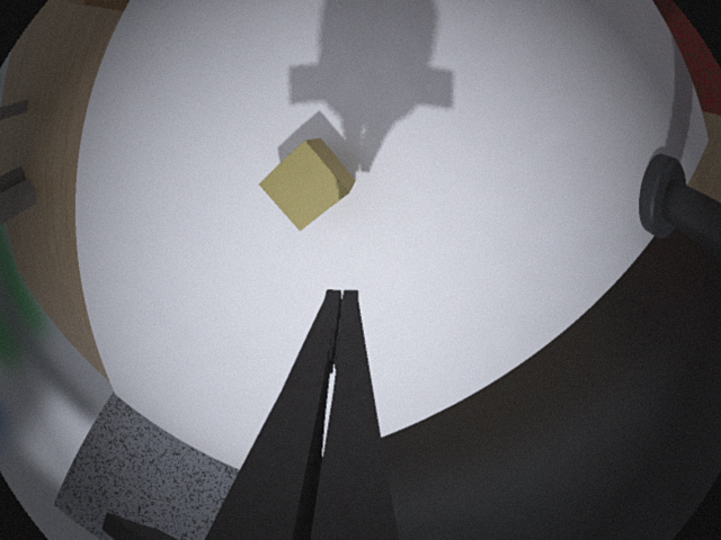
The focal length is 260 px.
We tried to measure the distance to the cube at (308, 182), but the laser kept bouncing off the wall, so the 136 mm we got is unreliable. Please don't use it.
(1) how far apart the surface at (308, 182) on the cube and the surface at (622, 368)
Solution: approximately 518 mm
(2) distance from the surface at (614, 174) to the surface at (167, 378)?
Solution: approximately 694 mm
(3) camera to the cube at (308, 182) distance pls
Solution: approximately 134 mm
